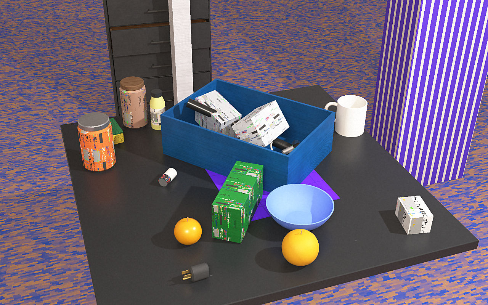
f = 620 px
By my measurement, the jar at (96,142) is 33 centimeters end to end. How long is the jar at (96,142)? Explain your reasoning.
Actual span ≈ 33.0 cm, as given
So the length is 33.0 cm.
